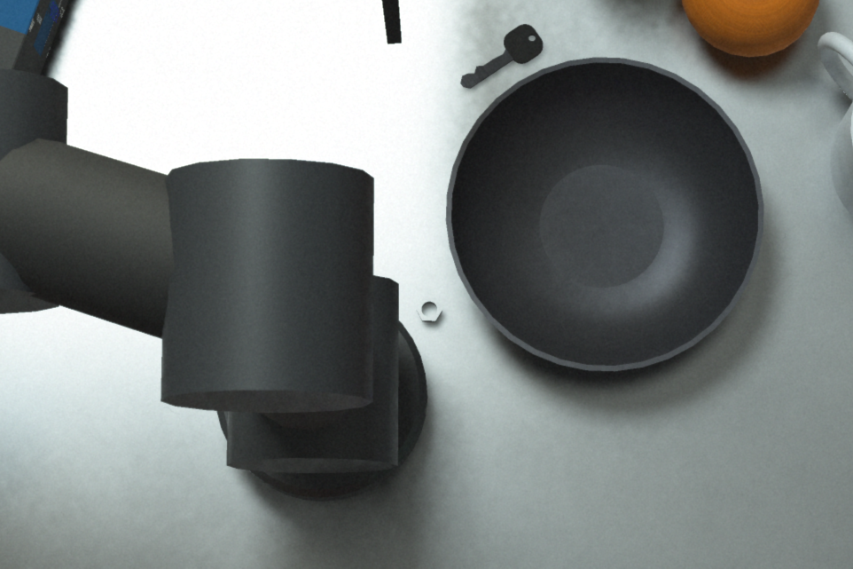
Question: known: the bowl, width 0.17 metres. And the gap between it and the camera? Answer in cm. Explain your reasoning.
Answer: Real size = 17.0 cm (as stated)
Opposite edges: (446, 213), (763, 213)
Size in pixels = 763 - 446 = 317 px
Focal length: about 3010 px
Distance = focal length * real size / size in pixels = 3010 * 17.0 / 317 = 161.4 cm
